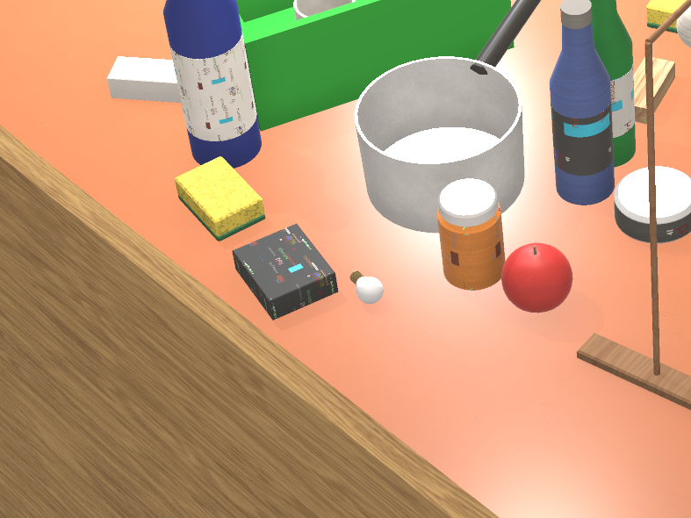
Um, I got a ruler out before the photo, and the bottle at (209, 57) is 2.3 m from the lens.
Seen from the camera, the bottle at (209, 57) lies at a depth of 2.3 m.
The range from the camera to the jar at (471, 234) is 2.17 m.
